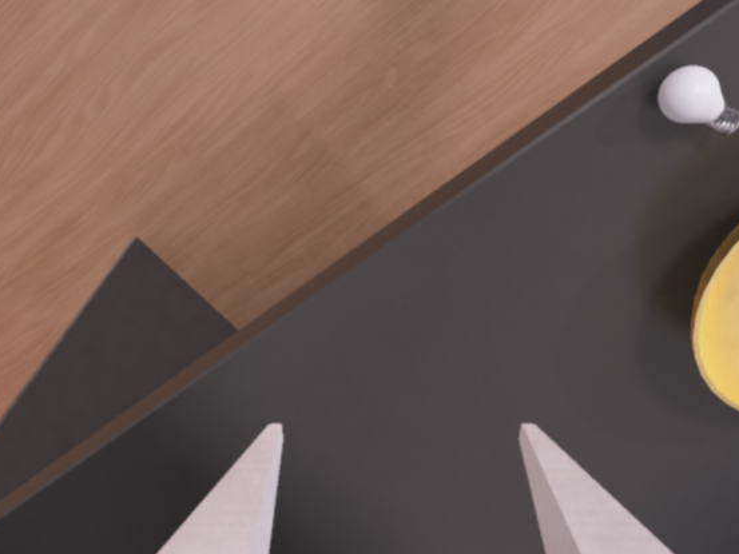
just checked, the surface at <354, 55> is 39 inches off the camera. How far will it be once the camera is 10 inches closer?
29 inches
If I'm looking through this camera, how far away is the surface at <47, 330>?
49 inches
